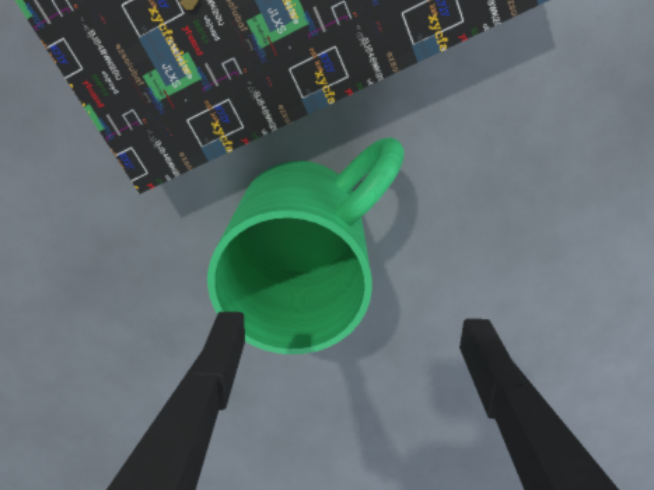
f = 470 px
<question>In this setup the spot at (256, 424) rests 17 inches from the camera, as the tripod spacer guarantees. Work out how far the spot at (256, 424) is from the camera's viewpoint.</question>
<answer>17 inches</answer>
